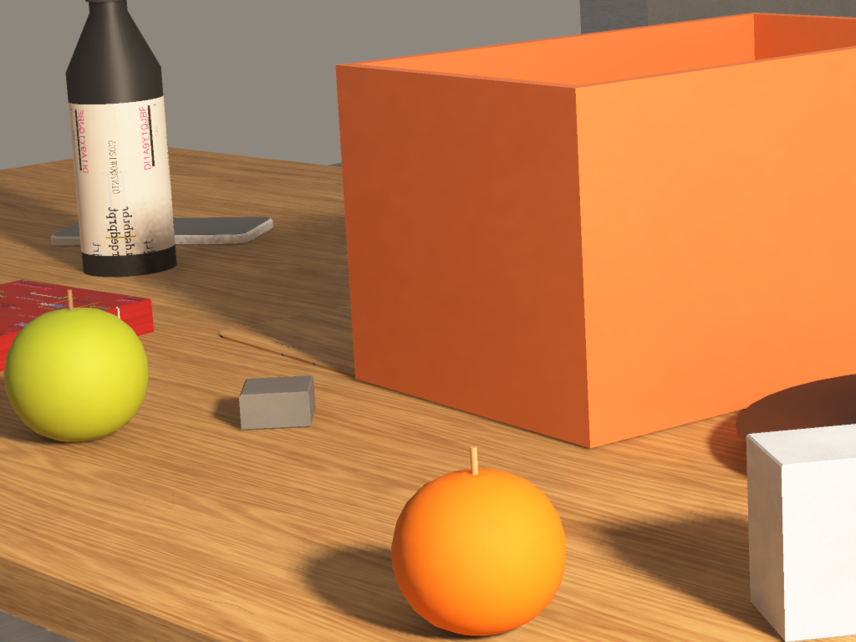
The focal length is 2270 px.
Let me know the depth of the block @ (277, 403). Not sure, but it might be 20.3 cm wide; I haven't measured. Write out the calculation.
Physical size ≈ 3.7 cm
Opposite edges: (240, 404), (314, 401)
Size in pixels = √((314 - 240)² + (404 - 401)²) = 74 px
Distance from the camera = focal length × physical size / size in pixels = 2270 × 3.7 / 74 = 113.5 cm
